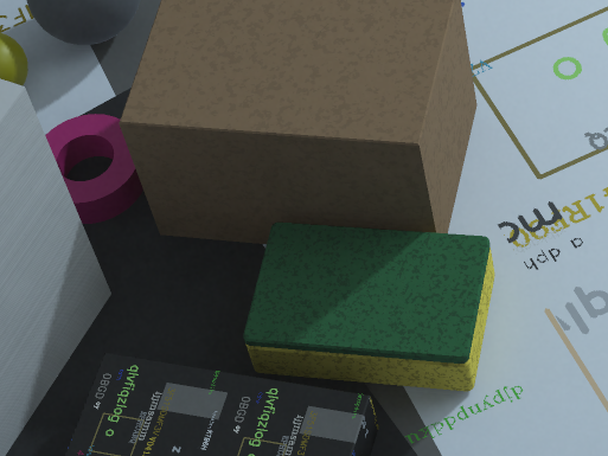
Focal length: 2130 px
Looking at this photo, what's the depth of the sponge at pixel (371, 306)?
104.3cm.

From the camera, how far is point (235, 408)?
102.2cm.

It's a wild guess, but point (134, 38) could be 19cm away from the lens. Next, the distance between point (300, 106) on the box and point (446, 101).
7.7cm.

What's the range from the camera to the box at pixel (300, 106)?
104.2cm.

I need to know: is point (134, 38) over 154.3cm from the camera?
No.

